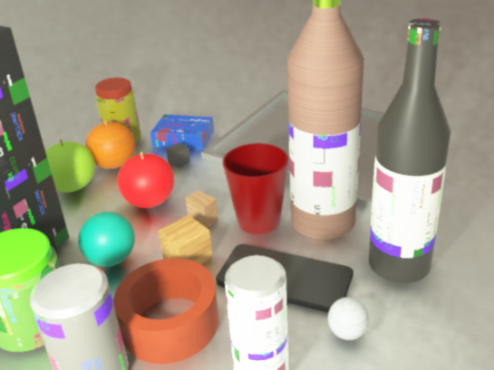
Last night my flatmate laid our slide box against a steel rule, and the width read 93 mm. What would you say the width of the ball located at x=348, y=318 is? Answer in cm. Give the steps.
Depth: about 58.8 cm
Edges: (328, 318), (368, 318)
Apparent span = 368 - 328 = 40 px
Focal length: about 570 px
Actual span = depth * apparent span / focal length = 58.8 * 40 / 570 = 4.1 cm
